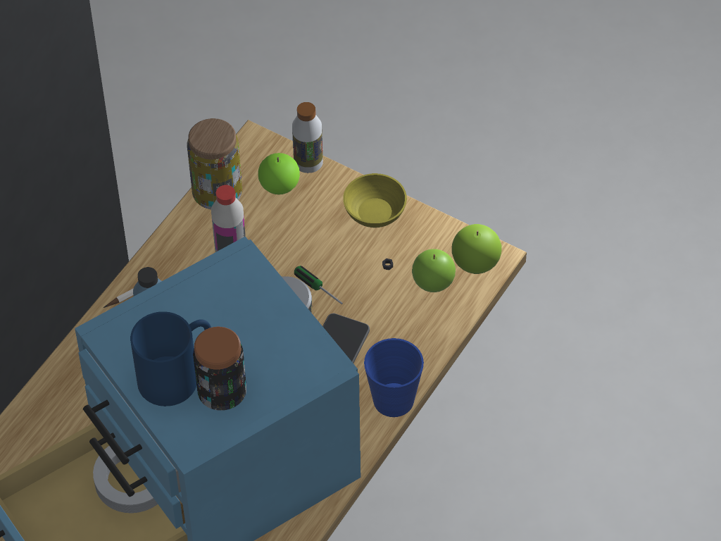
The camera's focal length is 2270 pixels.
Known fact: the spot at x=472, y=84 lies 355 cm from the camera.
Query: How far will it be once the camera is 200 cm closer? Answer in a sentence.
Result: That would be 155 cm.
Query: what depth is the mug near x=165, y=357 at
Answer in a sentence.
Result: The depth is 230 cm.
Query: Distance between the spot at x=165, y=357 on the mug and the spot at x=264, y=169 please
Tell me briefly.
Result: Straight line: 42 cm.
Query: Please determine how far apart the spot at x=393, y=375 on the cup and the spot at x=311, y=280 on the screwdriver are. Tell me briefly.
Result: 16 cm
